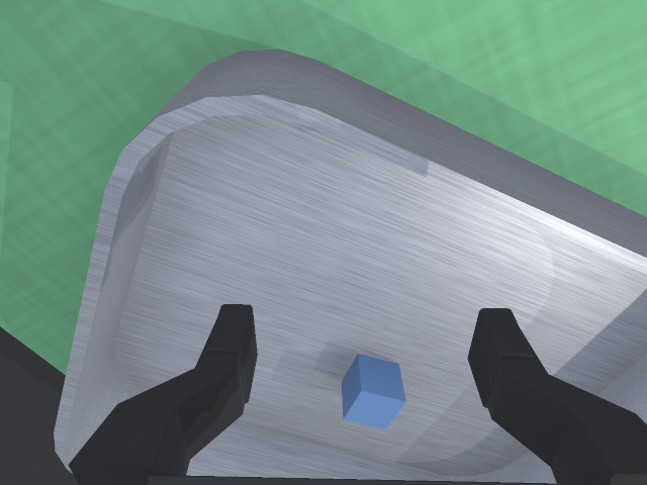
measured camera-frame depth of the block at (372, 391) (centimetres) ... 23.1
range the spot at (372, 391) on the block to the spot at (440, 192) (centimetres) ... 10.7
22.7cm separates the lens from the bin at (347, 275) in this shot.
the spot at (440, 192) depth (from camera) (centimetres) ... 20.2
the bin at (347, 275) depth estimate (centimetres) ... 22.7
